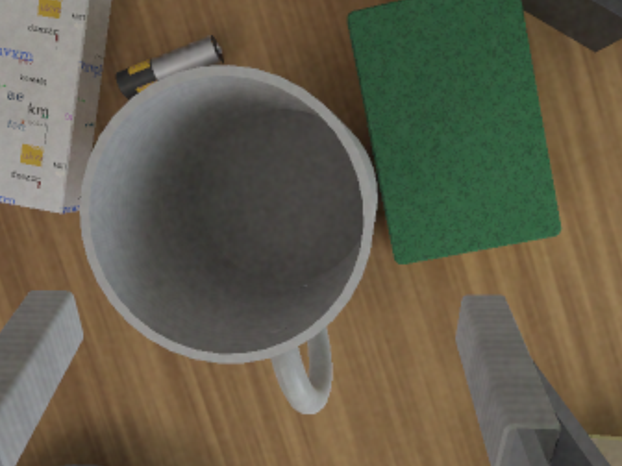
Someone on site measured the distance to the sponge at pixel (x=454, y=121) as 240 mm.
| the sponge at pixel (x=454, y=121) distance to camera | 240 mm |
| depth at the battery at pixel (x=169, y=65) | 268 mm |
